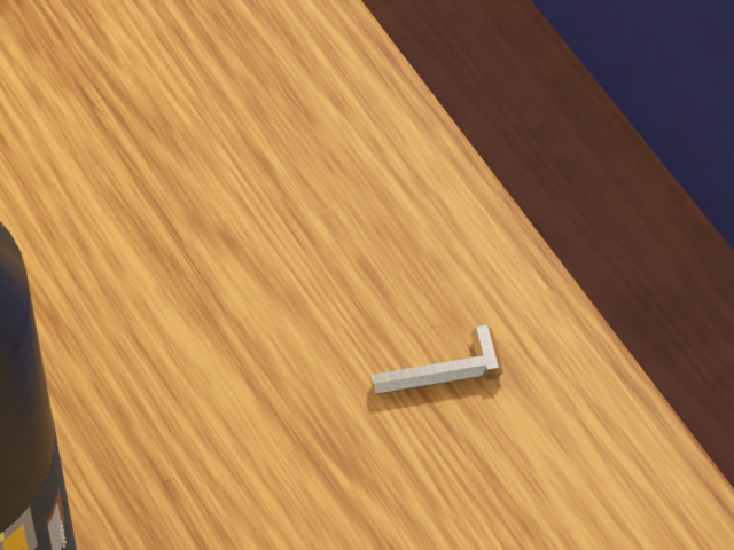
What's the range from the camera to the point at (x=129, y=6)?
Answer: 125.5 centimeters
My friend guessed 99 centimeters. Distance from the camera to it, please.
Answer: 125.5 centimeters
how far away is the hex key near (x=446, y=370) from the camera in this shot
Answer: 113.3 centimeters
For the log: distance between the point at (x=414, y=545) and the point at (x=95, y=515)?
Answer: 11.7 centimeters
